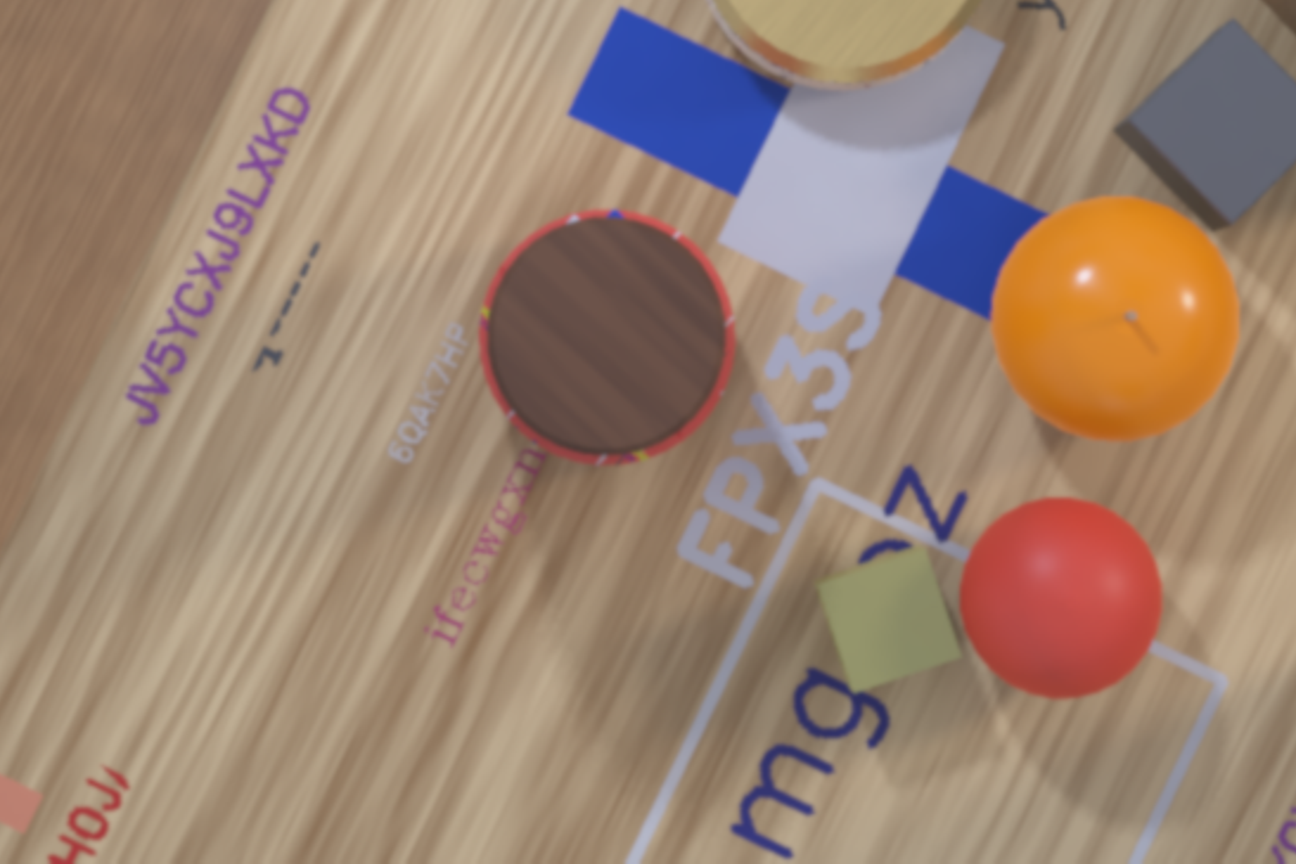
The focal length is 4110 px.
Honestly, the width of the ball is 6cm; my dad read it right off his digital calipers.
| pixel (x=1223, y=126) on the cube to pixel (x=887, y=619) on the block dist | 18cm |
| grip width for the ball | 6cm |
